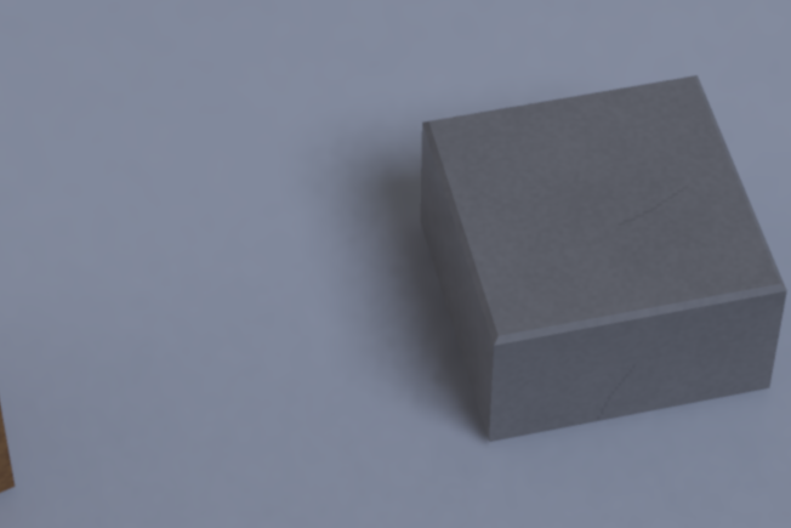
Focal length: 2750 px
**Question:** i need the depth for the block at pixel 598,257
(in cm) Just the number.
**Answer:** 30.6

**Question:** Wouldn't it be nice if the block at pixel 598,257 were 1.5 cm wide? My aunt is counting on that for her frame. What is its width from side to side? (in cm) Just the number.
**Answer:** 3.8

